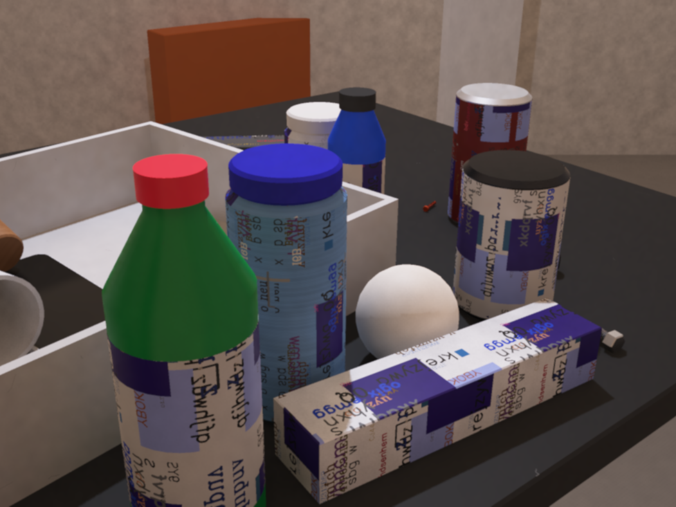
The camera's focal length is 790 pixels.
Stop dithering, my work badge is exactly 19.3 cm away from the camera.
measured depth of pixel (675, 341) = 55.2 cm
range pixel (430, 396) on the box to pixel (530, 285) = 16.3 cm
